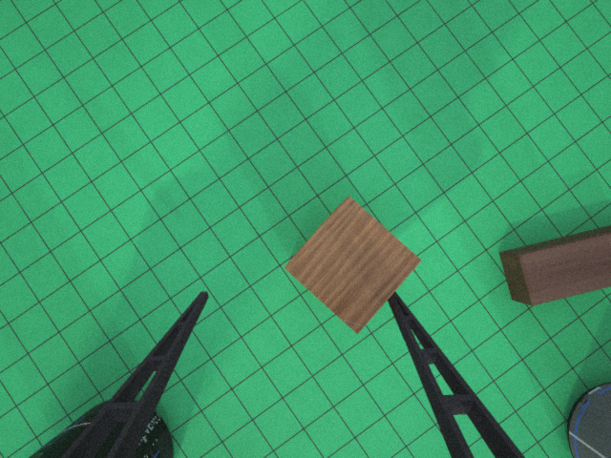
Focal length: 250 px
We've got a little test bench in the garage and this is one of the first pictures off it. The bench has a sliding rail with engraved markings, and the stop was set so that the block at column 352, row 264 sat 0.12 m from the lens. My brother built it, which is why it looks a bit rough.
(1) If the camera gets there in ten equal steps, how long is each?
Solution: 0.012 m
